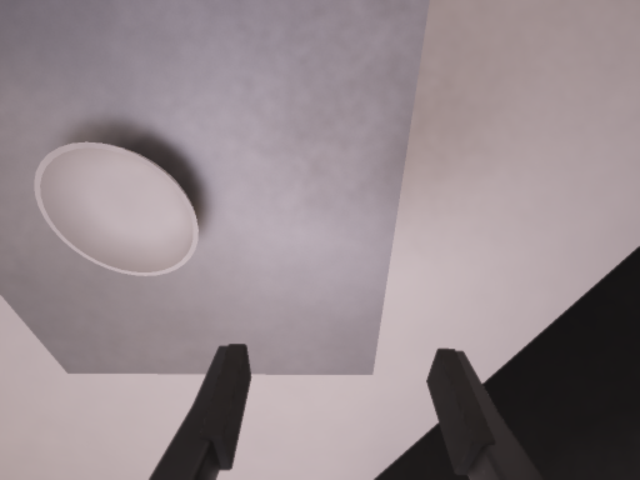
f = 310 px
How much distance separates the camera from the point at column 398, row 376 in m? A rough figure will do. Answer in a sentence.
Measured from the camera, the point at column 398, row 376 is 0.32m away.
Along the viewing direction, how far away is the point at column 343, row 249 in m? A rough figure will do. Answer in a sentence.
The camera depth at the point at column 343, row 249 is 0.22m.
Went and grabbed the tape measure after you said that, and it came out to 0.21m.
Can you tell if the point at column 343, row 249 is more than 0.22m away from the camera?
no
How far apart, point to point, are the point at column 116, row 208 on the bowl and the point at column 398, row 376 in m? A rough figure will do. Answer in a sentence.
From the point at column 116, row 208 on the bowl to the point at column 398, row 376 it is 0.27m.
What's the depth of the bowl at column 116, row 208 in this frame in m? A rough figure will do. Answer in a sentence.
In camera coordinates, the bowl at column 116, row 208 has a depth of 0.19m.
